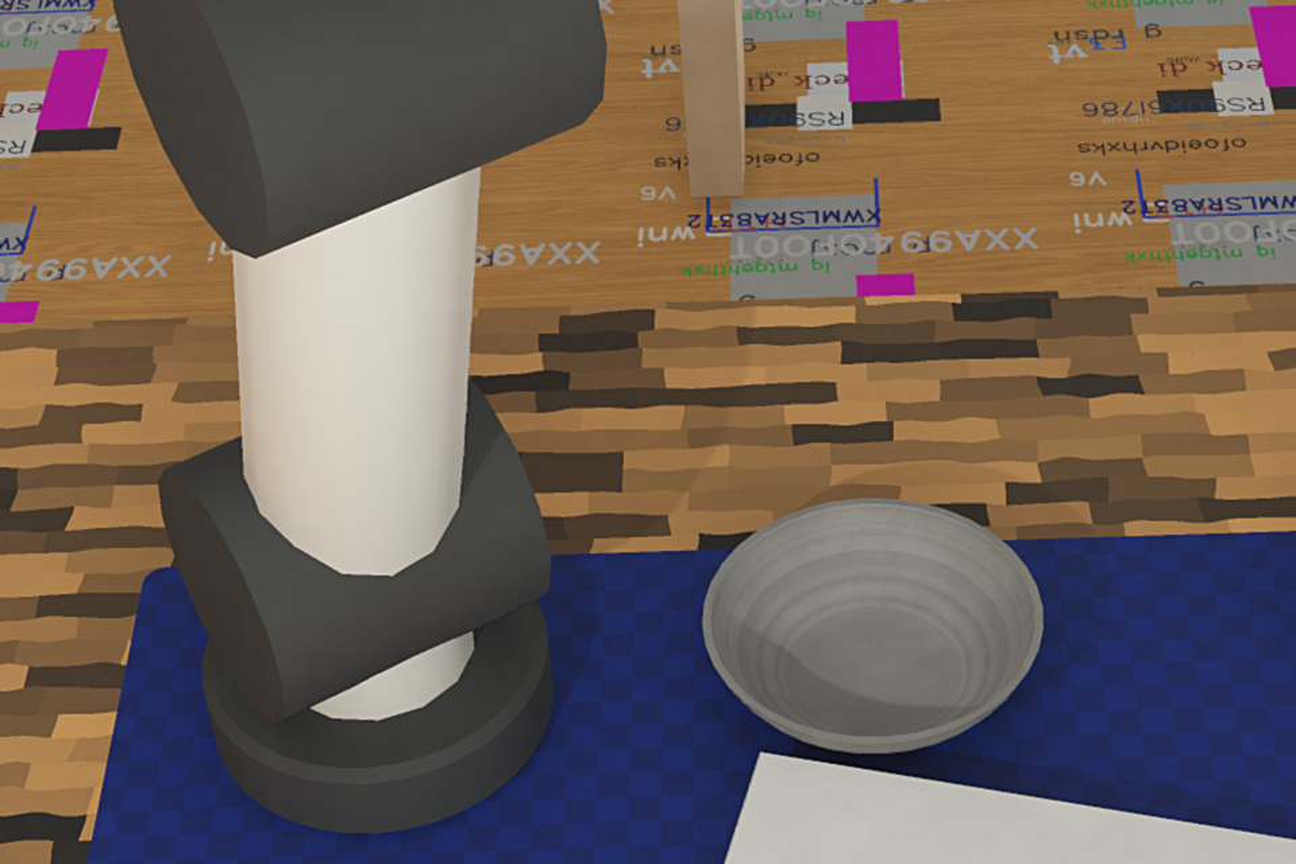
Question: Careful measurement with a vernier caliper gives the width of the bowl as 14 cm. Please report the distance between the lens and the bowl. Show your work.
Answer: Physical size ≈ 14.0 cm (given)
Edge pixels: (702, 625), (1042, 625)
Size in the image = 1042 - 702 = 340 px
Focal length ≈ 2980 px
Distance from the camera = focal length · physical size / size in the image = 2980 · 14.0 / 340 = 122.7 cm
